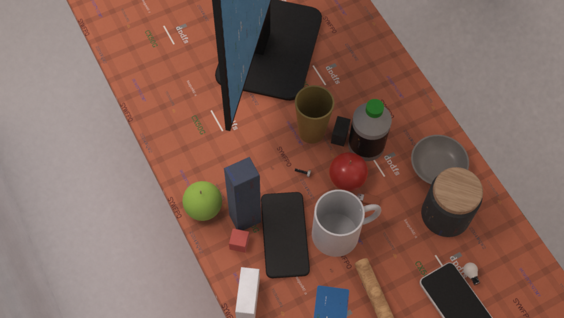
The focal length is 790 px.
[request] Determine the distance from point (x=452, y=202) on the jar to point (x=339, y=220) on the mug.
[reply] About 0.7 ft.
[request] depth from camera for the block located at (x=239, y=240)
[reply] About 4.4 ft.
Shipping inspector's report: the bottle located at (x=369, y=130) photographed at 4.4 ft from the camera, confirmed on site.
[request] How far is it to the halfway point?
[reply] 2.2 ft.
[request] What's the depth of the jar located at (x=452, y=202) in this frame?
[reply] About 4.2 ft.
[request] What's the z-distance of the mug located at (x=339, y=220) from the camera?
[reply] About 4.5 ft.
